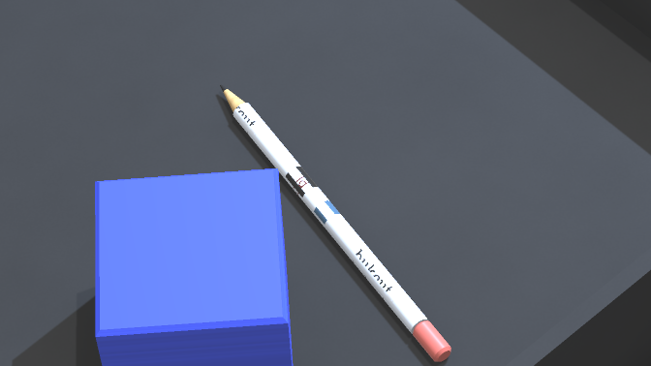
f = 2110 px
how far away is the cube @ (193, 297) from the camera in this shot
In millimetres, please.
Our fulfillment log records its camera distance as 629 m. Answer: I think there's been a mix-up: it looks like 629 mm, not 629 m.
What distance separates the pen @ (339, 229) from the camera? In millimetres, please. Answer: approximately 703 mm
